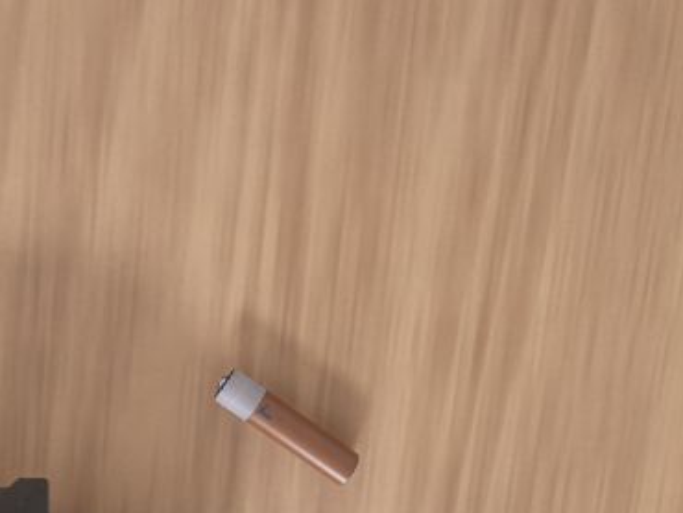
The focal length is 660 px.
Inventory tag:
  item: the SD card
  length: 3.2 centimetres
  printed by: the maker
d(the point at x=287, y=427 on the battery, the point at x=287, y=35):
10.8 centimetres
